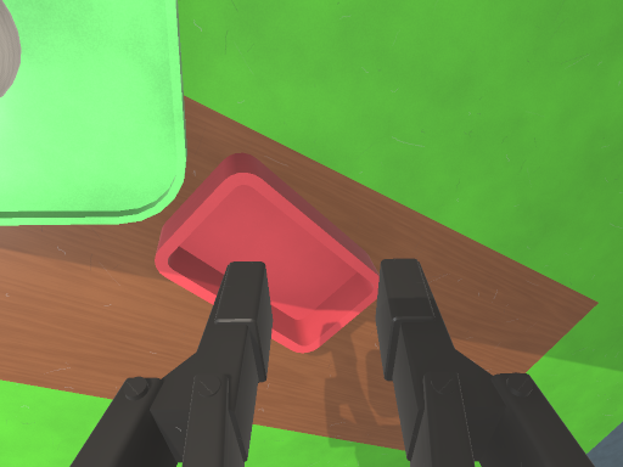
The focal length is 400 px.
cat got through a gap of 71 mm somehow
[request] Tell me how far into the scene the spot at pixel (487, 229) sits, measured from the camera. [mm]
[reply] 277 mm
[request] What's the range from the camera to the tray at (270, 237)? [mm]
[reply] 244 mm
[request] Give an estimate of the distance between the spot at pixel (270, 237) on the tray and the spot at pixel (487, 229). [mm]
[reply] 149 mm
